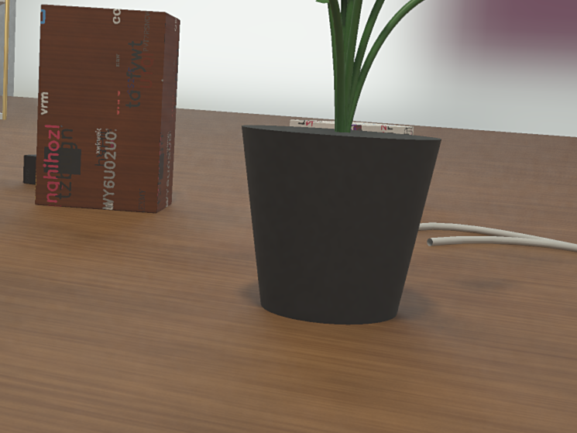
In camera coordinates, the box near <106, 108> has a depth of 74 cm.
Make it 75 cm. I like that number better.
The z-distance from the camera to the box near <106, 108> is 74 cm.
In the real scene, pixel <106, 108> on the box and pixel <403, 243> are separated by 39 cm, point to point.
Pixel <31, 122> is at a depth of 227 cm.
